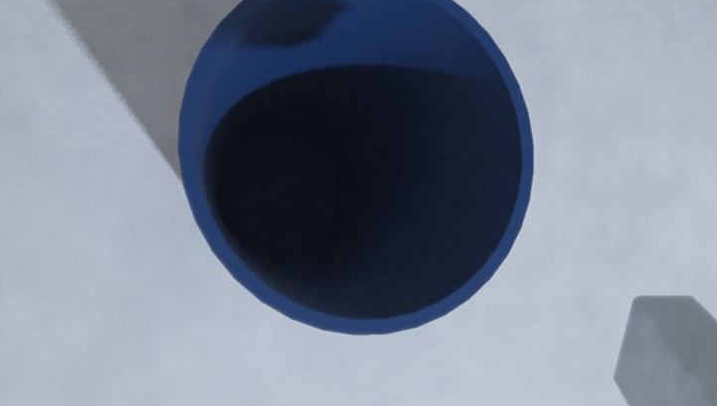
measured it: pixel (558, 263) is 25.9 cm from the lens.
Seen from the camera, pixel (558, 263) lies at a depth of 25.9 cm.
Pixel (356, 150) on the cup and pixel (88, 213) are 9.7 cm apart.
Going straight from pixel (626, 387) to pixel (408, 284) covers 5.7 cm.
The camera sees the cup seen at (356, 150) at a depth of 19.9 cm.
